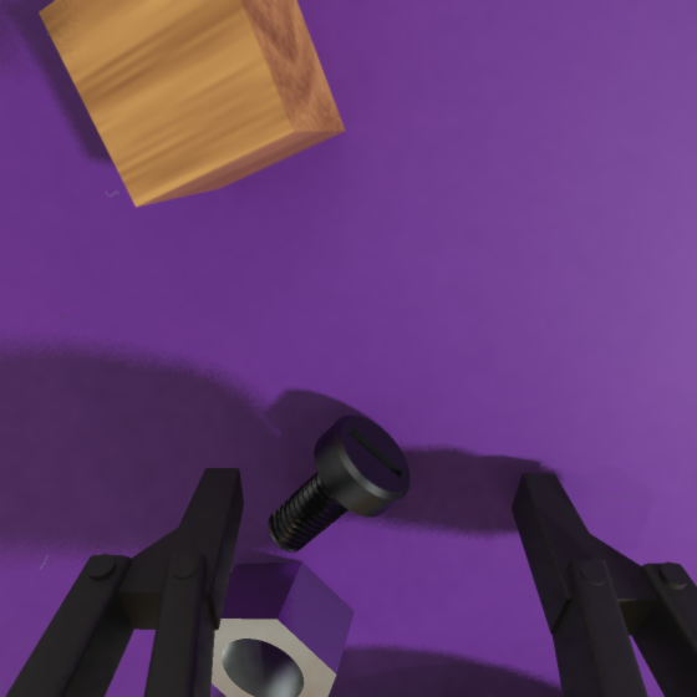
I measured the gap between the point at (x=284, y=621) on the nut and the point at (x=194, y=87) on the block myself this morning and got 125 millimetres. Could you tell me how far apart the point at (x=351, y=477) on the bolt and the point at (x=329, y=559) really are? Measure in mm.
53 millimetres.
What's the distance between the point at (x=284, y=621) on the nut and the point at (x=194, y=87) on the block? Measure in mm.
125 millimetres.
